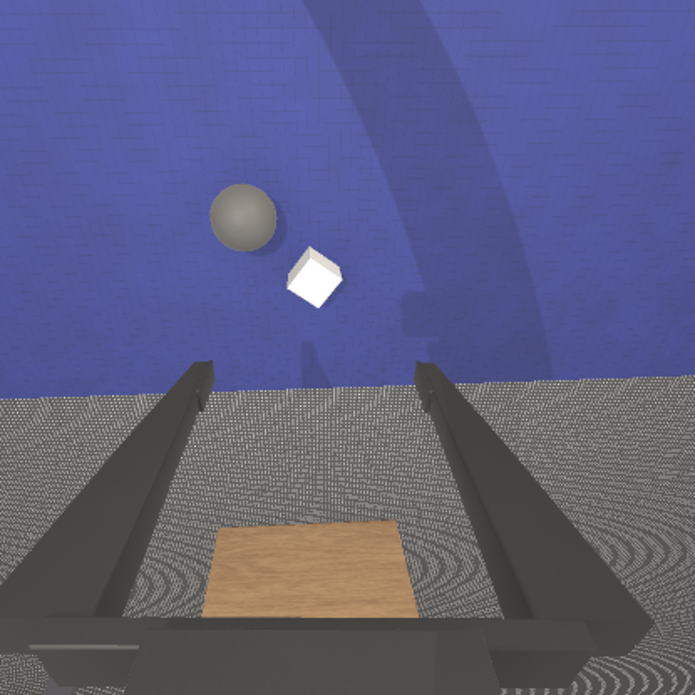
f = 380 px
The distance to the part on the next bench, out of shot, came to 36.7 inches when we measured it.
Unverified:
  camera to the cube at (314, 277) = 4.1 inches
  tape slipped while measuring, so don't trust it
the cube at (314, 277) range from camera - 13.4 inches
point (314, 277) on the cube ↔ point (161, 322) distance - 7 inches
